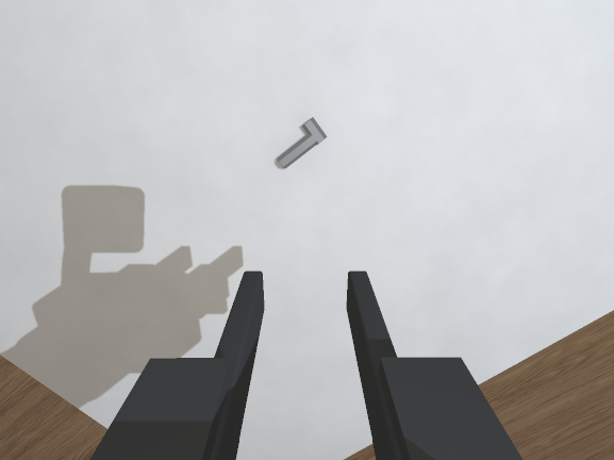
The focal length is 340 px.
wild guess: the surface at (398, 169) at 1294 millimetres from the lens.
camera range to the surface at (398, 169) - 247 millimetres
